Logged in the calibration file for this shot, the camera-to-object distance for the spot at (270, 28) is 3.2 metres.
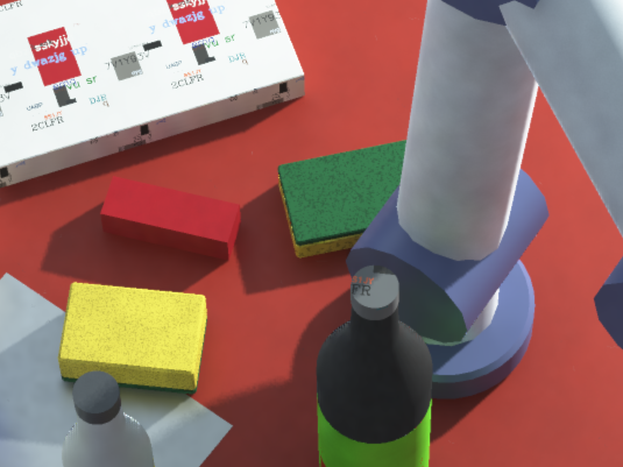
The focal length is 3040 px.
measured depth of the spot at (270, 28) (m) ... 3.2
